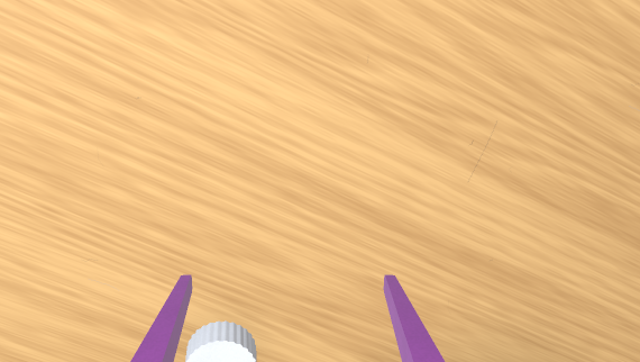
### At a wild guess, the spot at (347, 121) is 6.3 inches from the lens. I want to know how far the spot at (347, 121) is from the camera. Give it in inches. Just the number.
8.6

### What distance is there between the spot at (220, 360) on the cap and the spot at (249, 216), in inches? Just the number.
2.4

